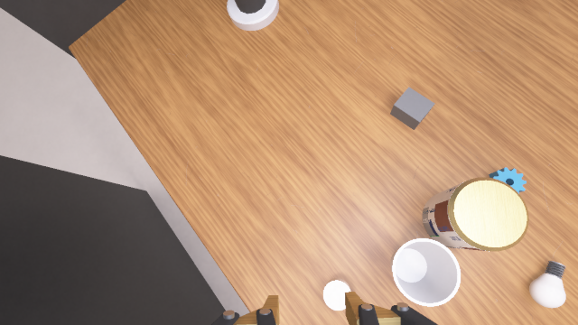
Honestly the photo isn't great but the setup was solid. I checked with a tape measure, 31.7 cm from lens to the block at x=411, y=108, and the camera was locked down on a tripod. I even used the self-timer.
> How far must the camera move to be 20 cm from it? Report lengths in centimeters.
11.7 cm
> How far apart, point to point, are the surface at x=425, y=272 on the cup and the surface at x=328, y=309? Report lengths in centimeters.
approximately 10.4 cm
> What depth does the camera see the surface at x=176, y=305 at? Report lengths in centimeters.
approximately 63.5 cm
